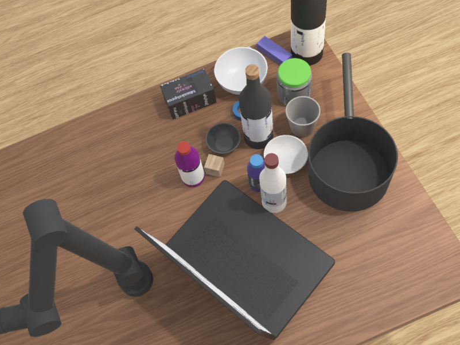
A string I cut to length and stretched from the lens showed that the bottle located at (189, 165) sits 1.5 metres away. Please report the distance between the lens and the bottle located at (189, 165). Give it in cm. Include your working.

Depth ~ 150.0 cm (your figure)
So the depth is 150.0 cm.
